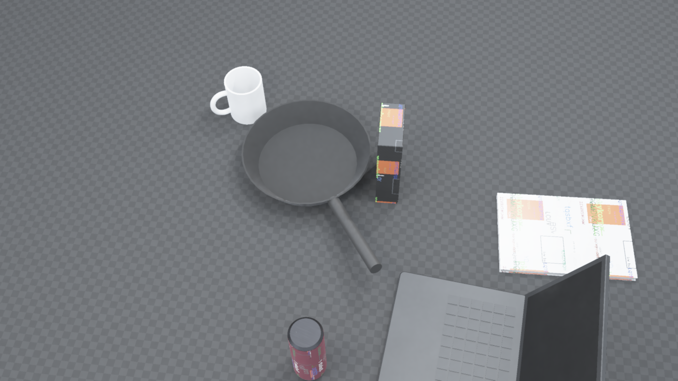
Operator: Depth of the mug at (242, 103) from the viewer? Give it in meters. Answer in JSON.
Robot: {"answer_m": 1.412}
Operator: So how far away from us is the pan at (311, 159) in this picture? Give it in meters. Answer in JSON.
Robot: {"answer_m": 1.411}
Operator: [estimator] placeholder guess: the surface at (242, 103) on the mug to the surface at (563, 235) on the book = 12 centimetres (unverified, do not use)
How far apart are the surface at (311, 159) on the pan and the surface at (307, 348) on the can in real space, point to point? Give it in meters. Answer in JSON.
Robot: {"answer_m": 0.445}
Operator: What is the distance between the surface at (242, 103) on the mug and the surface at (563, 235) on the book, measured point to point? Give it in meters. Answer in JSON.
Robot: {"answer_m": 0.634}
